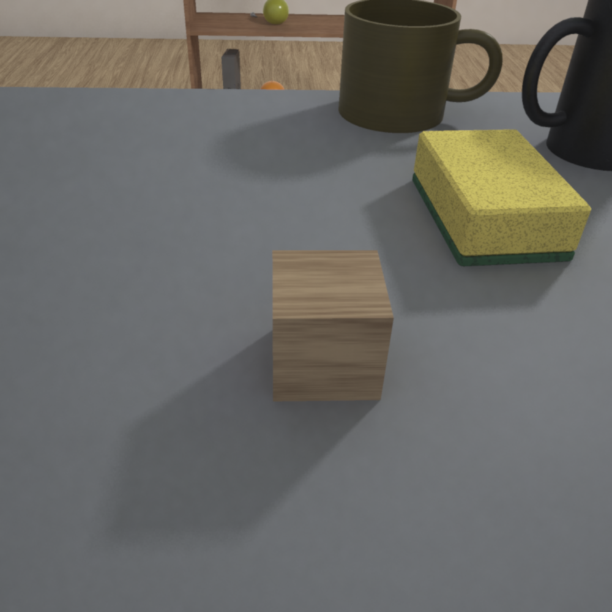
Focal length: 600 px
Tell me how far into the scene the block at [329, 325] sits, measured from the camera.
The depth is 22.3 centimetres.

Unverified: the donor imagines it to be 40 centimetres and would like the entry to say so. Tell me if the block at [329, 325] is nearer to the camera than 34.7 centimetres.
yes

